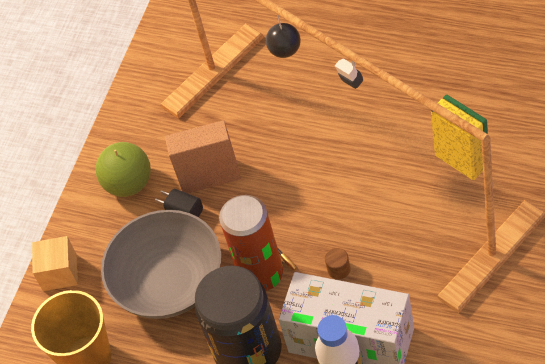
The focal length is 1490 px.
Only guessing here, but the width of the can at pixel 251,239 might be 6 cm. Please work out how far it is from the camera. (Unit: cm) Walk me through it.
True size: about 5.2 cm
Opposite edges: (229, 250), (274, 236)
Size in pixels = sqrt((274 - 229)^2 + (250 - 236)^2) = 47 px
Depth = focal length * true size / size in pixels = 1490 * 5.2 / 47 = 164.9 cm
